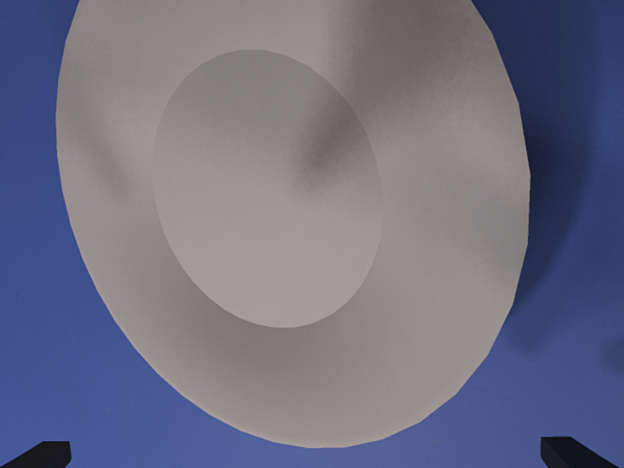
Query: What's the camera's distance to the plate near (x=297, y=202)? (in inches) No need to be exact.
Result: 5 in.
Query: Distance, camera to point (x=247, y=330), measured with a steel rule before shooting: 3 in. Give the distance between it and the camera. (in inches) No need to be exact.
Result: 3 in from the camera.
